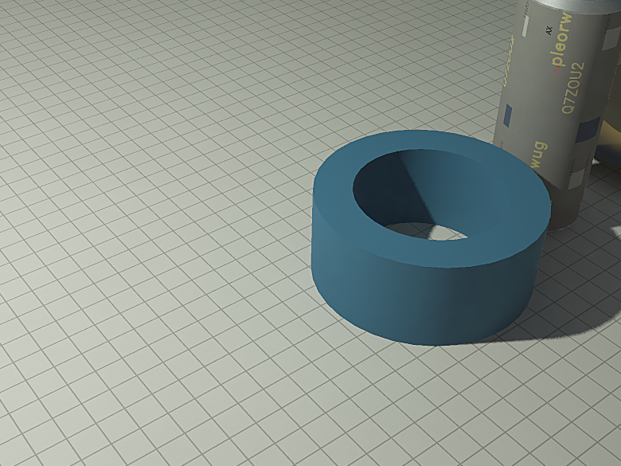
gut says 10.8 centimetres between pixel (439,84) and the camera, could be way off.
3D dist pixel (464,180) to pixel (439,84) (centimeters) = 17.1
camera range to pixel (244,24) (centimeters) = 68.1
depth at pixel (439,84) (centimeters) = 61.1
